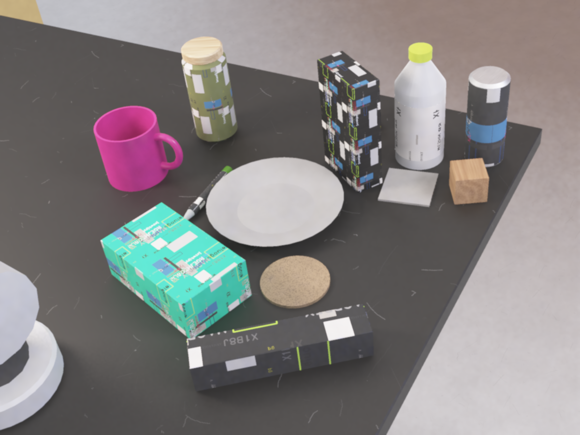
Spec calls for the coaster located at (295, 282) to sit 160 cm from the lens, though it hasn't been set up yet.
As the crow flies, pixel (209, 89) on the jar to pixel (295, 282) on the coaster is 33.9 cm.
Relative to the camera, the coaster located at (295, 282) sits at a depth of 98 cm.
